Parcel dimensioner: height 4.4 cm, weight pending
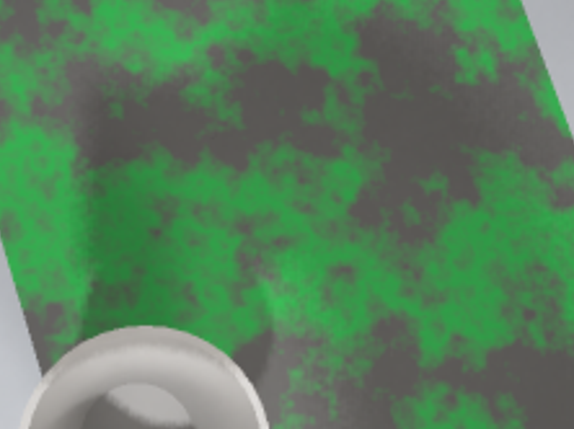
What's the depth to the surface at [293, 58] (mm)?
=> About 399 millimeters.
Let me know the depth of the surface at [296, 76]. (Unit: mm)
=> About 397 millimeters.
